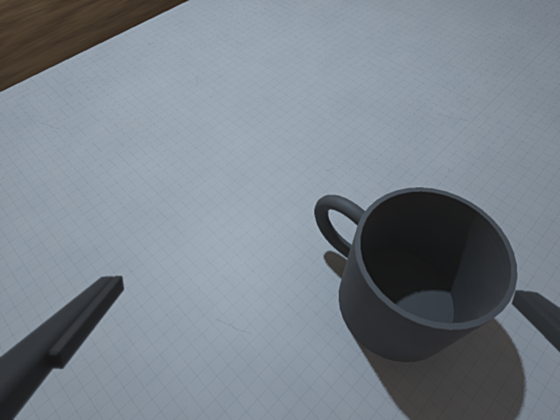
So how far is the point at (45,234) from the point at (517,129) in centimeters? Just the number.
44
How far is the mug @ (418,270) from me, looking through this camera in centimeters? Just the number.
26.7
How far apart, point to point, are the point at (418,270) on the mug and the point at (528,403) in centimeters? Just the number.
10.1
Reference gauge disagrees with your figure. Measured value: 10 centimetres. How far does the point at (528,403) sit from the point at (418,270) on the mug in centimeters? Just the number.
10
